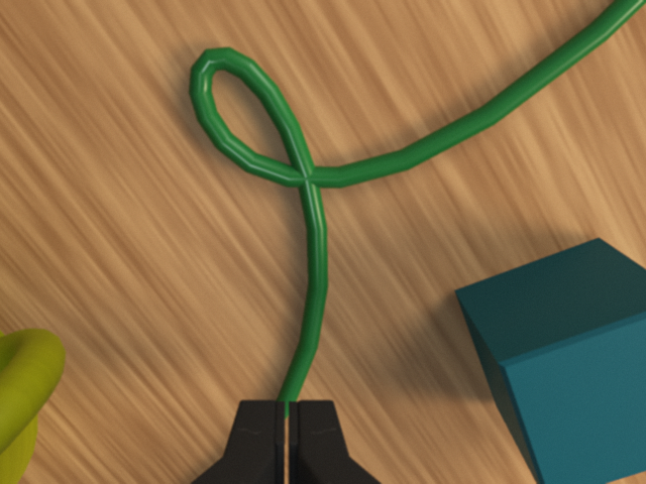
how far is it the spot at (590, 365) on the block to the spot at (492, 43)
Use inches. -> about 2.9 in
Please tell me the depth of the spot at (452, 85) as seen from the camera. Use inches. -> about 5.5 in
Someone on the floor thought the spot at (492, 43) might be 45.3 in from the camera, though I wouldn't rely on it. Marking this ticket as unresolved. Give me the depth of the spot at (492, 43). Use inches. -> about 5.4 in
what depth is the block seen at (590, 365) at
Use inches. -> about 4.7 in
